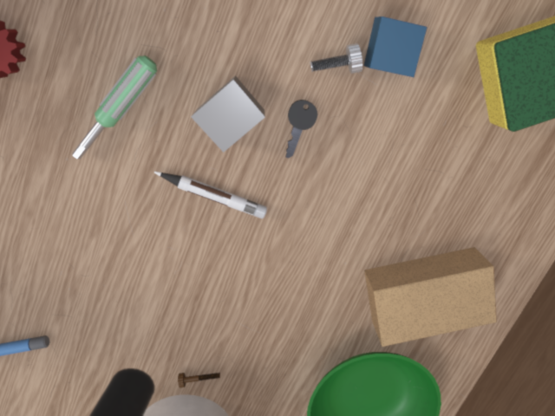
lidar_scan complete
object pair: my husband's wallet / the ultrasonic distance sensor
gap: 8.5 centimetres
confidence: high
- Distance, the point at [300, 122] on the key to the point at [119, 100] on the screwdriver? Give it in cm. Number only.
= 12.5
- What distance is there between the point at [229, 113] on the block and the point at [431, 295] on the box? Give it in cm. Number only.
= 20.4
